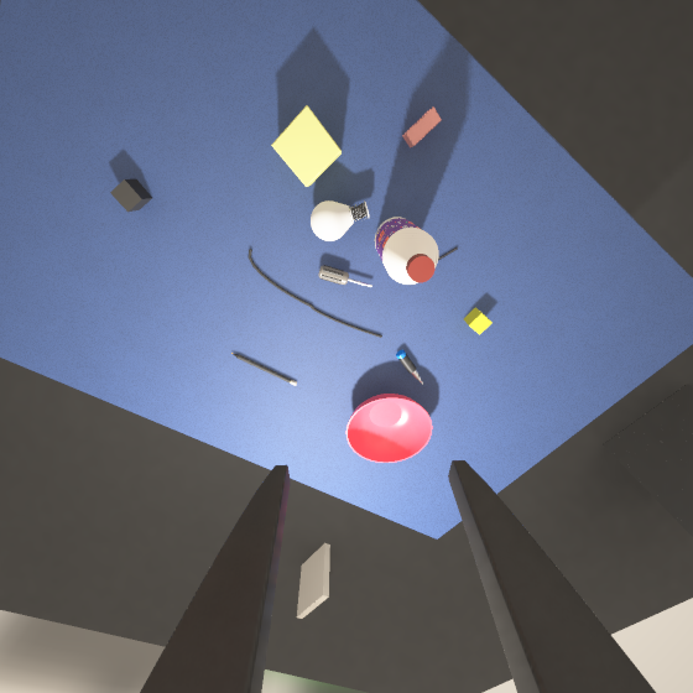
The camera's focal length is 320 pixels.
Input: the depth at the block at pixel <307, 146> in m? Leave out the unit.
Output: 0.405
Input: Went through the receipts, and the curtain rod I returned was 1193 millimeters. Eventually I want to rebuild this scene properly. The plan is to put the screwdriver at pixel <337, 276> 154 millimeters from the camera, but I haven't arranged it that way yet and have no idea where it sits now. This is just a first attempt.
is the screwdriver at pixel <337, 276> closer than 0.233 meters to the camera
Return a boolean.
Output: false
